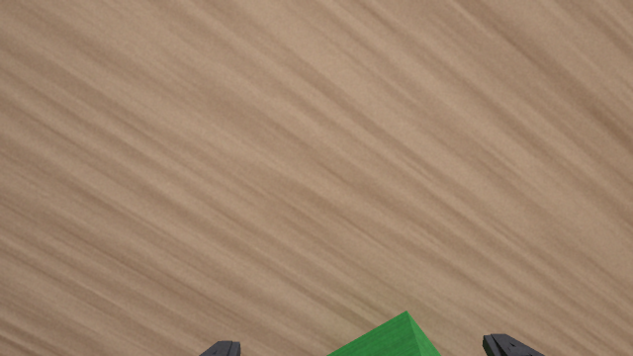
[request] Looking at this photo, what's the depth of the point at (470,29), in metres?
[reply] 0.119 metres.
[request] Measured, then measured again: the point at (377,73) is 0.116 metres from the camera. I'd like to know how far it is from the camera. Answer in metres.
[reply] 0.116 metres.
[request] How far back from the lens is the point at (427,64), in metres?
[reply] 0.115 metres.
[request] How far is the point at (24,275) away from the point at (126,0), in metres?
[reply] 0.097 metres.
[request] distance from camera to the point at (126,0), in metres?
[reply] 0.109 metres.
